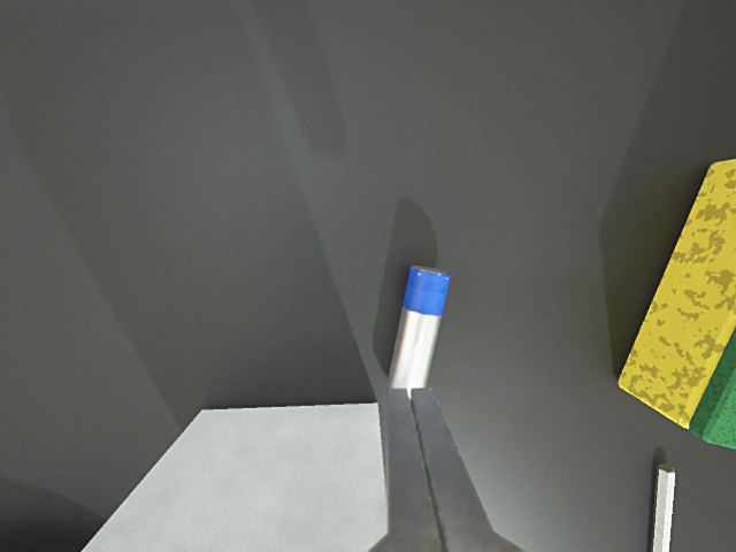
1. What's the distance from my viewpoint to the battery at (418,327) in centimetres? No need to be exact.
about 11 cm
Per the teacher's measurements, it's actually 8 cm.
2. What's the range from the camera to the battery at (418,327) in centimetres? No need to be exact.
8 cm
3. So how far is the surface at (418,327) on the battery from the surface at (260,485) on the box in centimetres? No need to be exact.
about 5 cm
